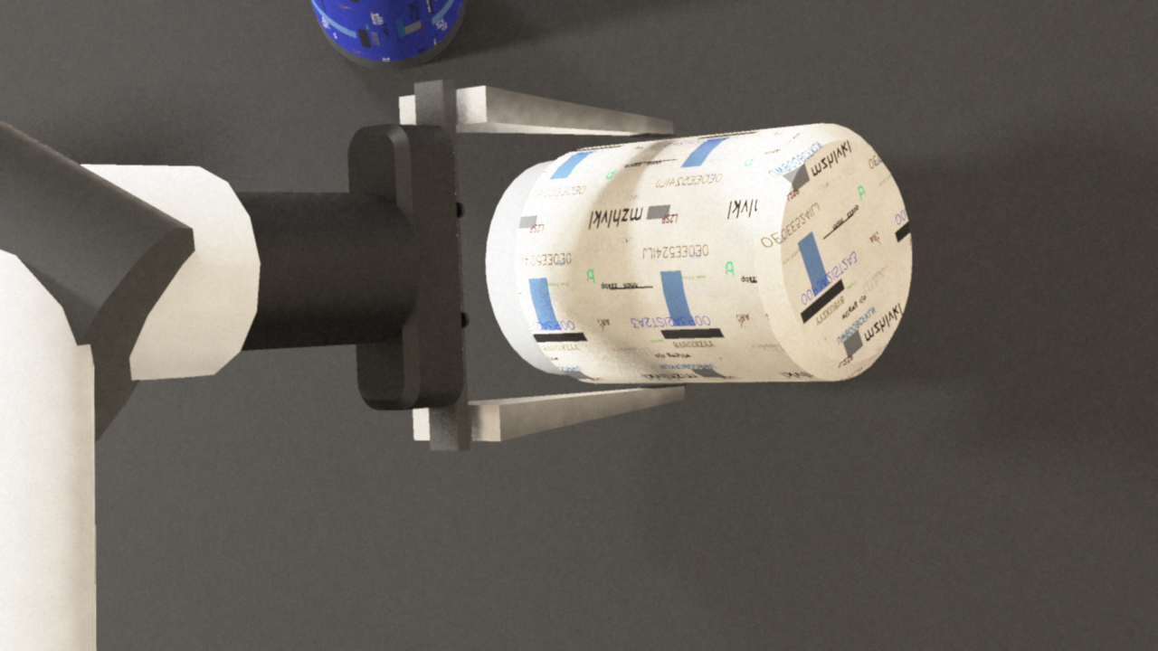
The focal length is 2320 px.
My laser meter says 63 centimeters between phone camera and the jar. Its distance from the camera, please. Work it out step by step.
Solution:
Distance from the camera = 63.0 cm (your figure)
Answer: 63.0 cm
